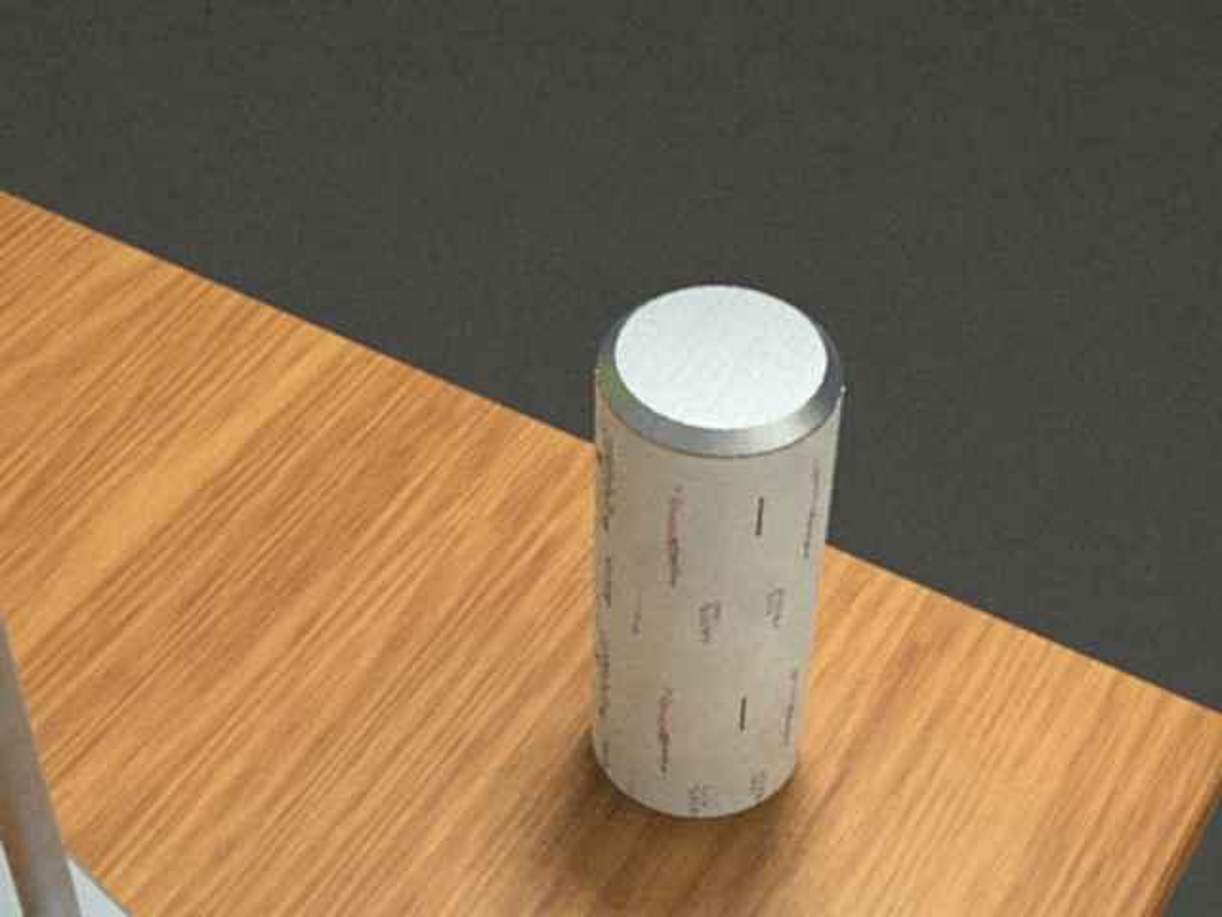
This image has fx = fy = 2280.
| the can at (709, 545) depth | 49 centimetres. |
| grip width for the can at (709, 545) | 5 centimetres. |
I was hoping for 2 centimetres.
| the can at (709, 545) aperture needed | 5 centimetres. |
